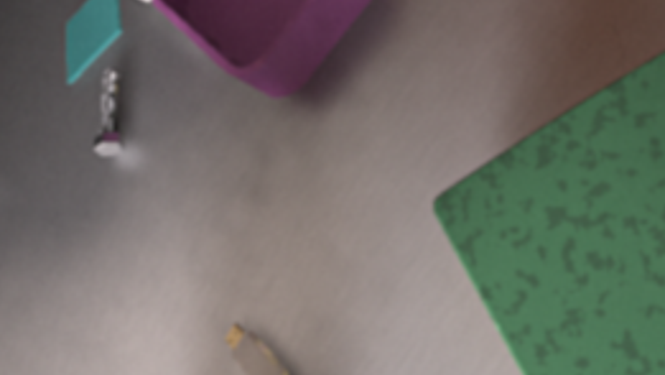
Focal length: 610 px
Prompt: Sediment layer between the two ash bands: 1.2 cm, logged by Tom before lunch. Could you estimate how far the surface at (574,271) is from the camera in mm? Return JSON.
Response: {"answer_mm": 124}

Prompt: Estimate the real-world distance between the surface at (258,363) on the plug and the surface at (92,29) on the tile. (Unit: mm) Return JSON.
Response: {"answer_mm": 219}

